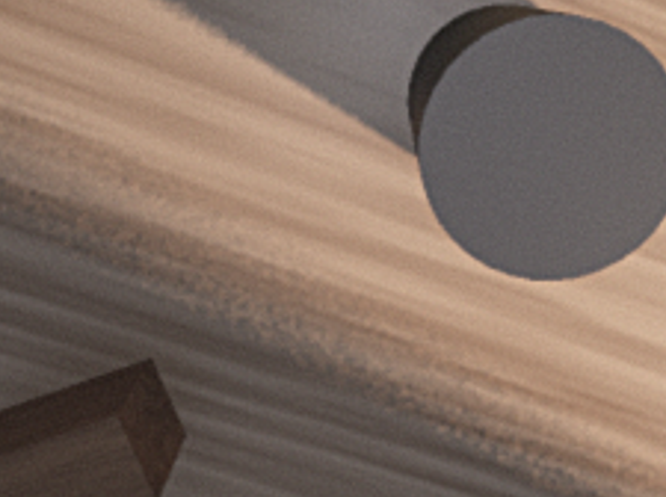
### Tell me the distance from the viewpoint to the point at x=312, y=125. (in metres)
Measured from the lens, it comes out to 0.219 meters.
0.219

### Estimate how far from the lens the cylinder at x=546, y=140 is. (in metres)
0.149

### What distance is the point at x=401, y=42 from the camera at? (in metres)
0.212

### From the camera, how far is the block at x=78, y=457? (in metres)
0.213

